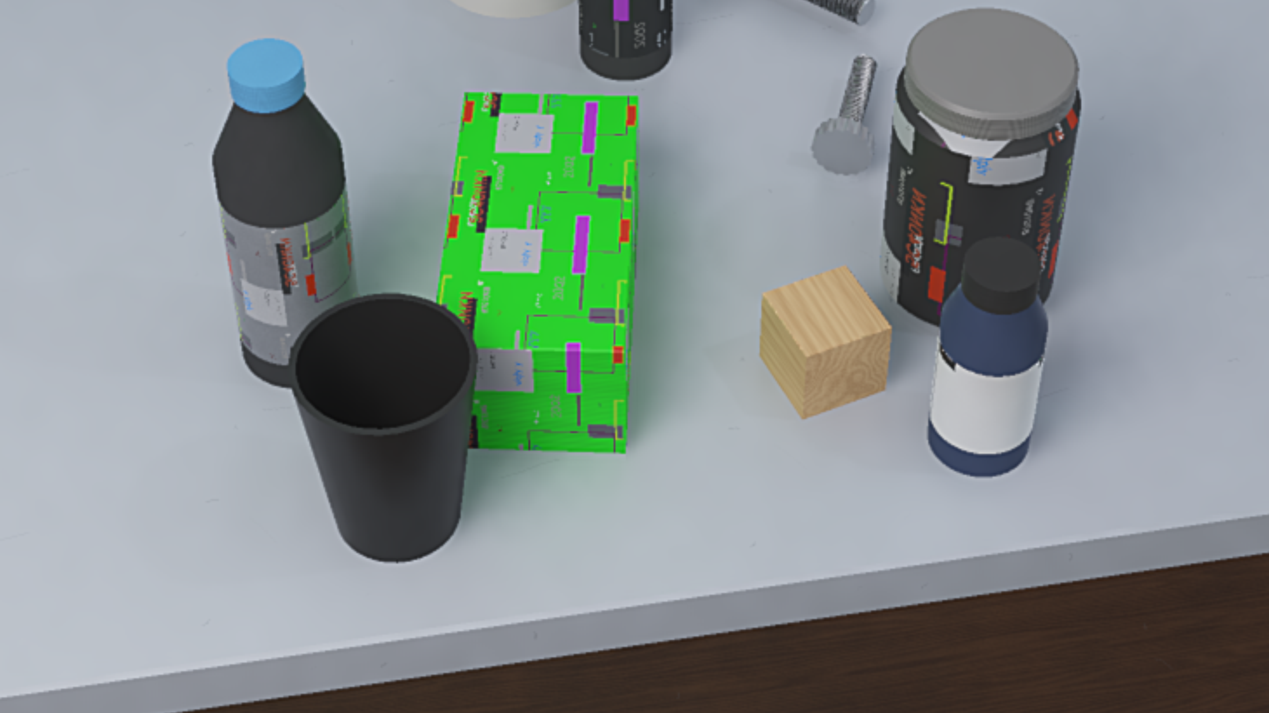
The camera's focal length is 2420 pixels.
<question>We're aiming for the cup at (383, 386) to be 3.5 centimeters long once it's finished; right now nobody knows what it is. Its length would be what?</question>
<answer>about 10.4 centimeters</answer>
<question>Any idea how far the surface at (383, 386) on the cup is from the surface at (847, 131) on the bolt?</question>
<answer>about 26.5 centimeters</answer>
